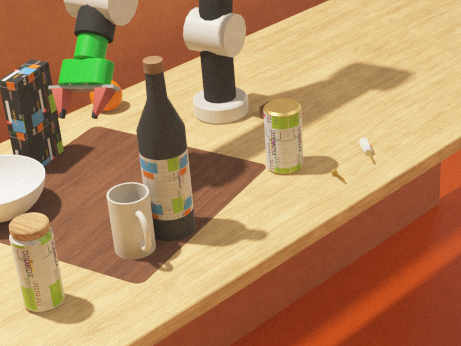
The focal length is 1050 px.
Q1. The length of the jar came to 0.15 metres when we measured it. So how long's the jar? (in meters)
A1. 0.15 metres

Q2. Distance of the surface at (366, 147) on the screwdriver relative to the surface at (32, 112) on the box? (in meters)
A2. 0.61 metres

